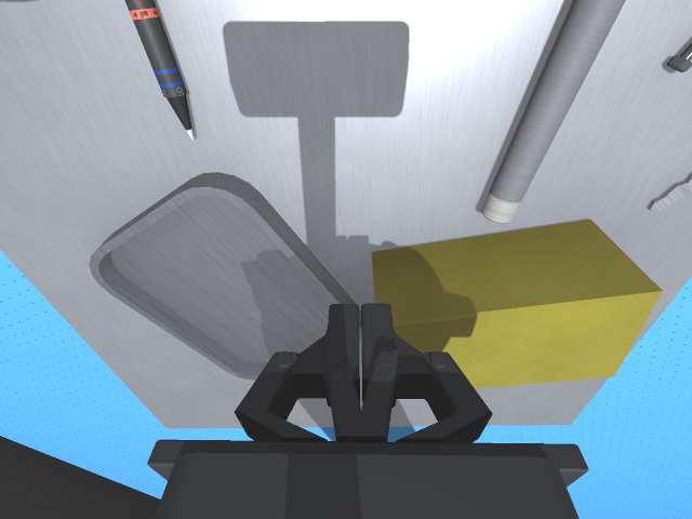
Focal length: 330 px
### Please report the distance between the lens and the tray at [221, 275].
Looks like 7.5 inches.

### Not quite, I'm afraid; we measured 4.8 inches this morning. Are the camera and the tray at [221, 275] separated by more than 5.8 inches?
nope

